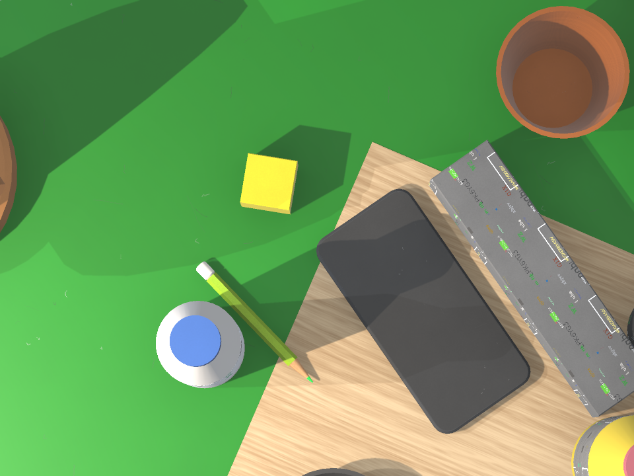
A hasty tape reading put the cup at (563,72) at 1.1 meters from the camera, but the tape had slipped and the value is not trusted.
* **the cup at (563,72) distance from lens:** 1.64 meters
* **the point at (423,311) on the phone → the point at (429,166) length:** 0.09 meters
